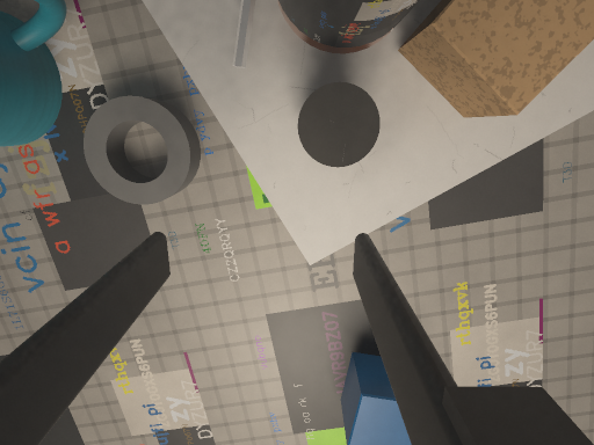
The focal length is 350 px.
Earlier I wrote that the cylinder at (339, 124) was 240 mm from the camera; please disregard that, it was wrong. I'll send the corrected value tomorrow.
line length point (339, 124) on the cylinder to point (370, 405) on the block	155 mm.
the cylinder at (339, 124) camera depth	138 mm.
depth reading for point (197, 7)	176 mm.
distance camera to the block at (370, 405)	196 mm.
